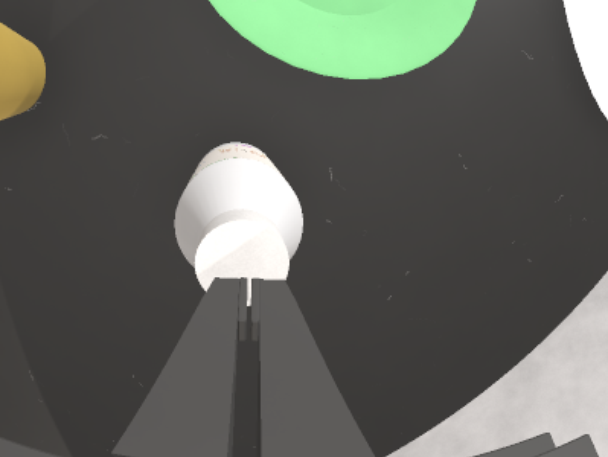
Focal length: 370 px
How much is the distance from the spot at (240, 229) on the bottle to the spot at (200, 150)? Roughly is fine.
approximately 13 centimeters
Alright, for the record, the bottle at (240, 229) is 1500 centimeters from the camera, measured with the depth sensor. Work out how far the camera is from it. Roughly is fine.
I think there's been a mix-up: it looks like 11 centimeters, not 1500 centimeters.
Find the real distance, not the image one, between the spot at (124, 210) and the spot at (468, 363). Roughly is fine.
approximately 34 centimeters
